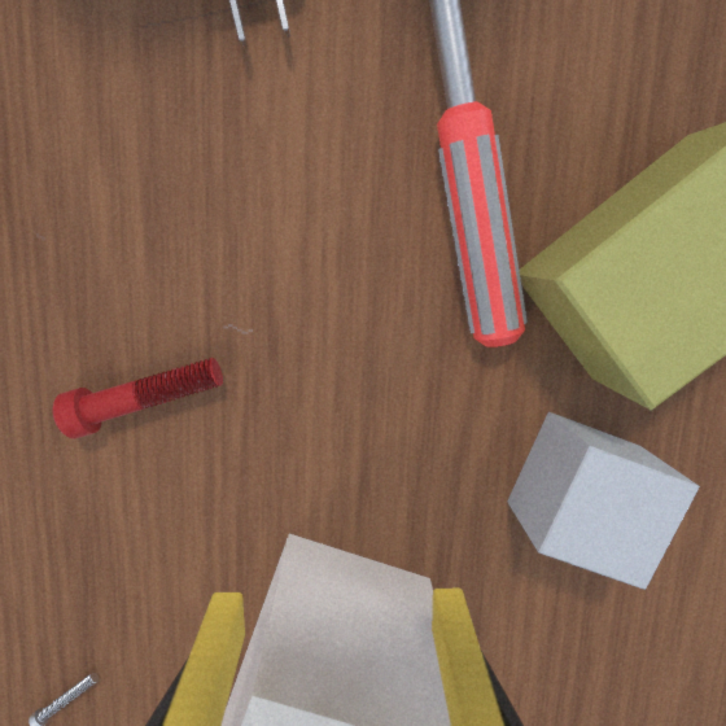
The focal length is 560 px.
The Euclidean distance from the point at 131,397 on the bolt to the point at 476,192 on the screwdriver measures 12.3 cm.
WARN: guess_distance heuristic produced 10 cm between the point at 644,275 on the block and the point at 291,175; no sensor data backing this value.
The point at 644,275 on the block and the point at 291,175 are 10.7 cm apart.
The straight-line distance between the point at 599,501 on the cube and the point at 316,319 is 10.2 cm.
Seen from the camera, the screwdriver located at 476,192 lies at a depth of 16.3 cm.
